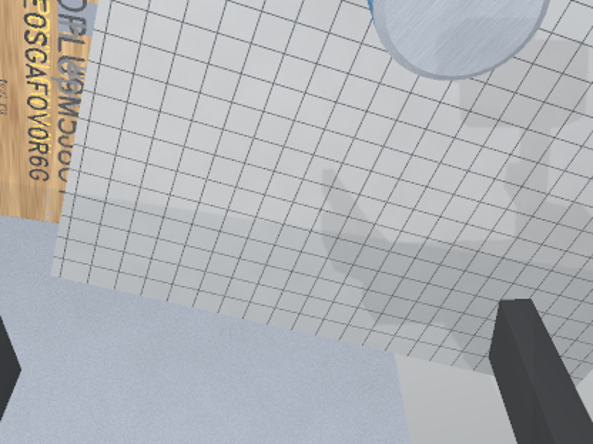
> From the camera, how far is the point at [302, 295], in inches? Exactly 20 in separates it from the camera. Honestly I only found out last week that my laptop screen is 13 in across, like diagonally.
20 in.
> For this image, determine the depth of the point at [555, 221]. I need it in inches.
18.4 in.
